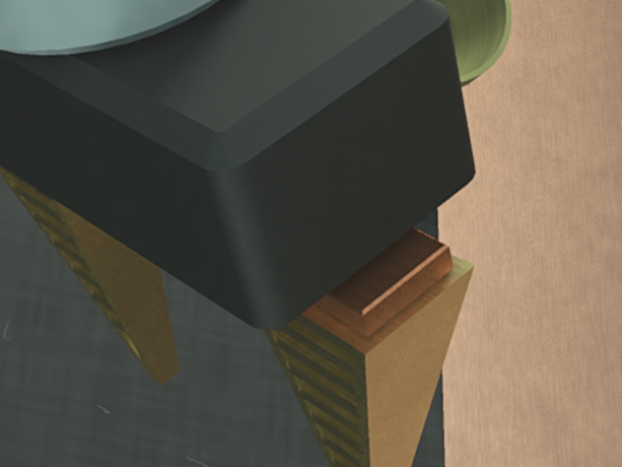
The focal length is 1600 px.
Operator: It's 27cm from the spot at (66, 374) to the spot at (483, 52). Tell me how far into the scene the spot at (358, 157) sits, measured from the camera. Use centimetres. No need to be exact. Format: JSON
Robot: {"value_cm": 26}
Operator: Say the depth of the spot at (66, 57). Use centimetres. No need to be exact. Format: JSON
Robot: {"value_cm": 27}
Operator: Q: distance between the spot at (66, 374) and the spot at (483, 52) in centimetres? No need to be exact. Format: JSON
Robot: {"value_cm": 27}
